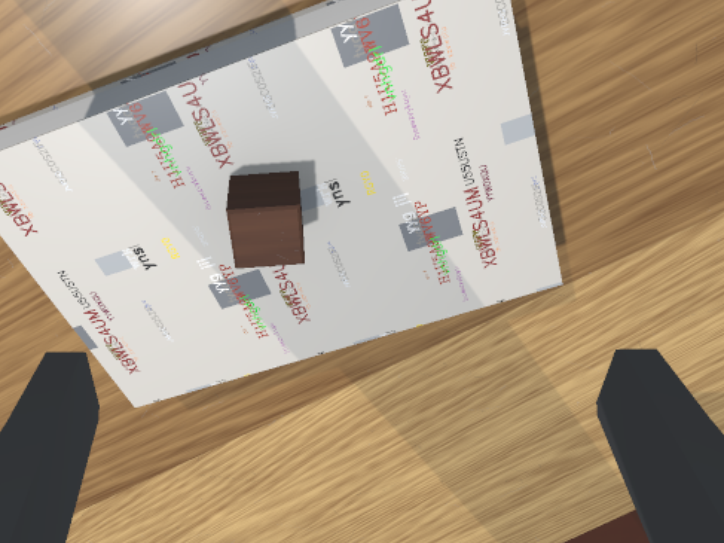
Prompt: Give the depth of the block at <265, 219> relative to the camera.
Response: Approx. 23.2cm

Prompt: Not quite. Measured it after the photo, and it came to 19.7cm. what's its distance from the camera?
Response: 19.7cm

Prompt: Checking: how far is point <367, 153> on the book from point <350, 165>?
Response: Approx. 0.7cm

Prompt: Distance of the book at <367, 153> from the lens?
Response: Approx. 21.1cm

